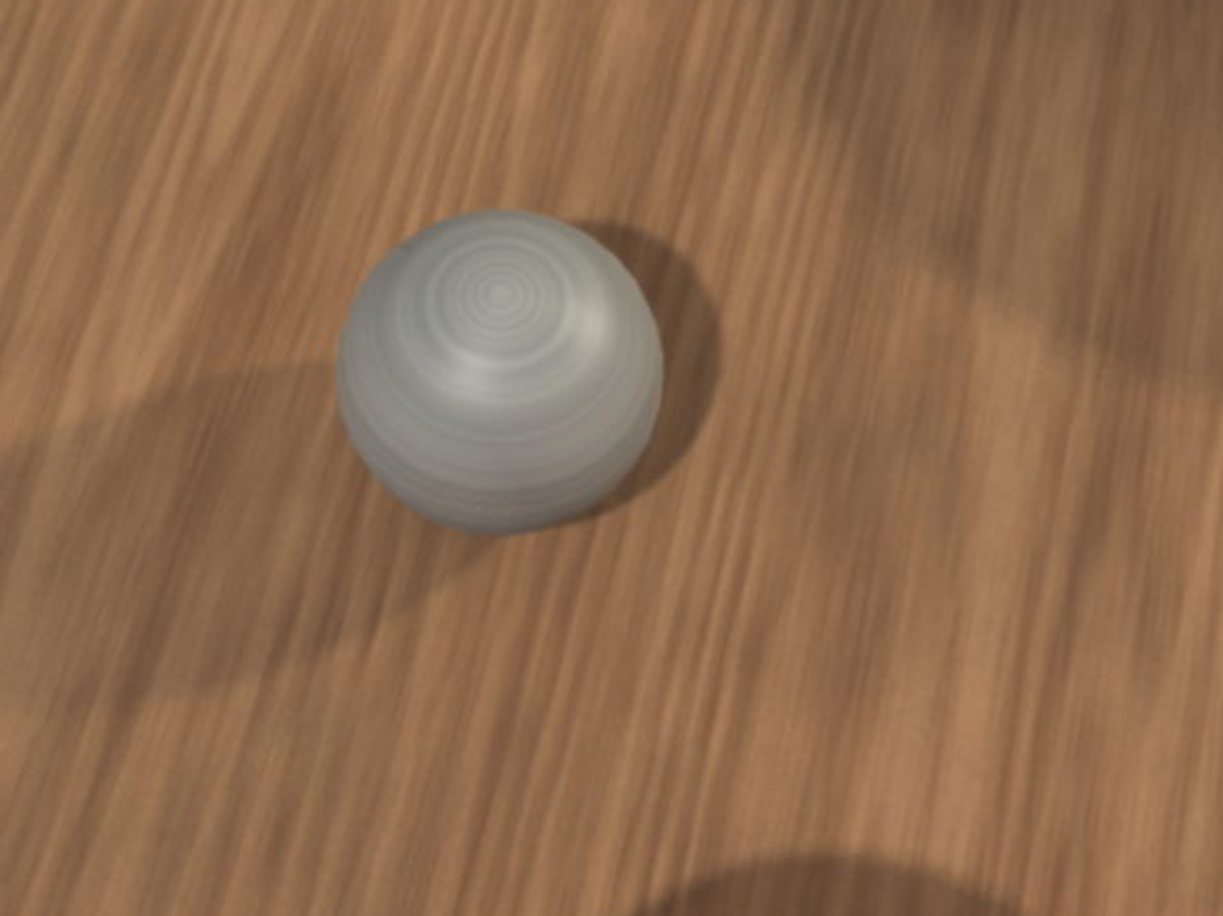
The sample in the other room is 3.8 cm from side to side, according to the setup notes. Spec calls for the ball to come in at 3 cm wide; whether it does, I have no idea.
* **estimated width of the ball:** 4 cm
